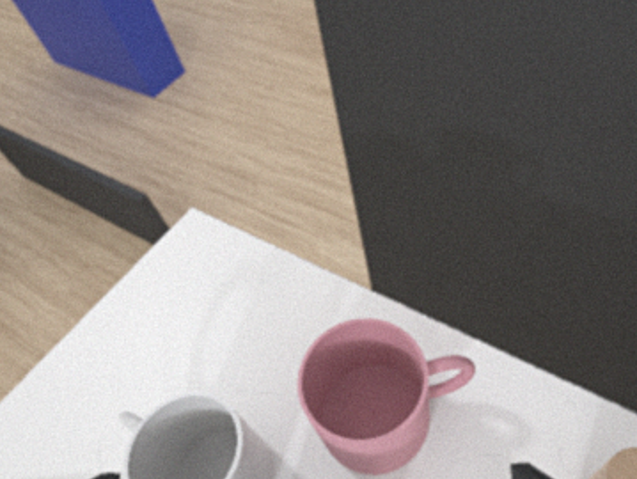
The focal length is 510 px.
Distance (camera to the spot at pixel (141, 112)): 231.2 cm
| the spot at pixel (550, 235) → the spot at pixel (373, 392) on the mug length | 41.8 cm |
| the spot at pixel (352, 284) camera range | 47.7 cm |
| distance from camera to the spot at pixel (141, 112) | 231.2 cm |
